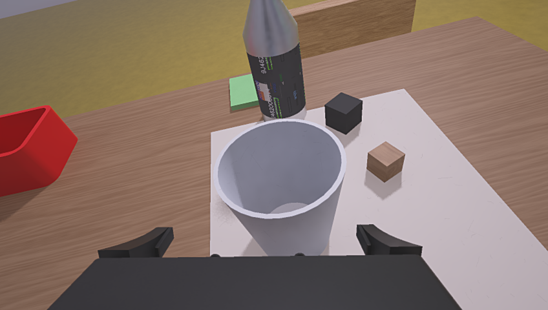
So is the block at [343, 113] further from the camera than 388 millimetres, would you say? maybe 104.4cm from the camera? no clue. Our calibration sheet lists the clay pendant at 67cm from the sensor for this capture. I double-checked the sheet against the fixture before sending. No.
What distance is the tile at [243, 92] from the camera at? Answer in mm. 419 millimetres.
